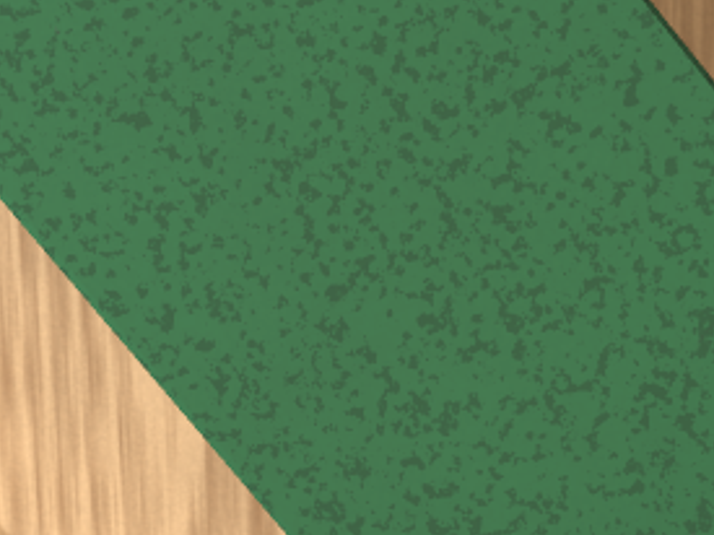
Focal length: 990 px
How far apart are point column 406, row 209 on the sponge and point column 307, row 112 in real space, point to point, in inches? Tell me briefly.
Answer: Straight line: 0.6 inches.
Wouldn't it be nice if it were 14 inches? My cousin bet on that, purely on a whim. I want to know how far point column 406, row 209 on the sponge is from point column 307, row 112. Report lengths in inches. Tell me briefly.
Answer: They're about 0.6 inches apart.
